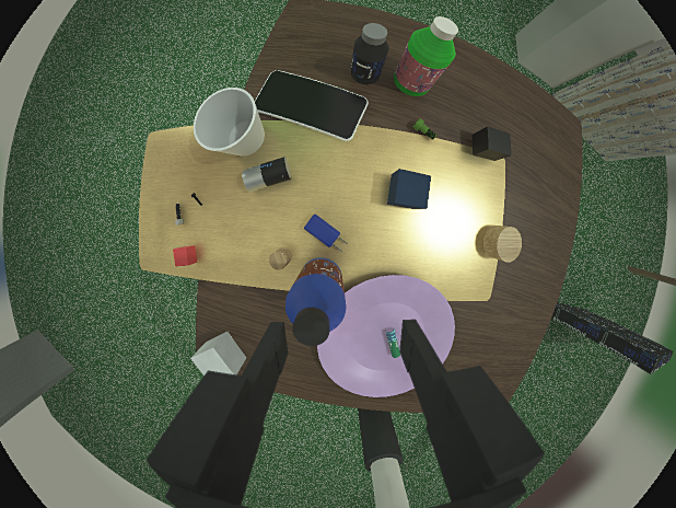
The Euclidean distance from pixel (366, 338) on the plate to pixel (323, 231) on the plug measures 7.1 inches.
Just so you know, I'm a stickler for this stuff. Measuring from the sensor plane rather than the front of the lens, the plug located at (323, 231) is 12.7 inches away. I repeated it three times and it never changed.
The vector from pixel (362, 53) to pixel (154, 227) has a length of 16.4 inches.
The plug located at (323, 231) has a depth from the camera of 12.7 inches.
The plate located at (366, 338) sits 14.2 inches from the camera.
